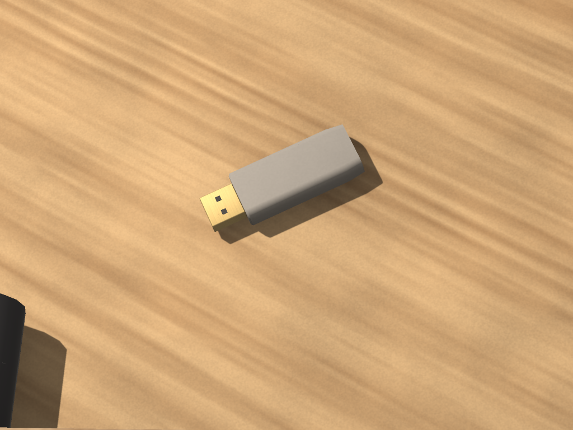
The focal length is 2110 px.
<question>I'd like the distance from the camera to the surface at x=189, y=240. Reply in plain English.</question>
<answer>Relative to the camera, the surface at x=189, y=240 sits at a depth of 27.7 inches.</answer>
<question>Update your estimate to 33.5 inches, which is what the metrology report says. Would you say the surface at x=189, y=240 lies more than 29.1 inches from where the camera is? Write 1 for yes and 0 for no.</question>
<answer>1</answer>
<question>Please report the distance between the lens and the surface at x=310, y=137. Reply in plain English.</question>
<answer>The surface at x=310, y=137 has a depth from the camera of 33.5 inches.</answer>
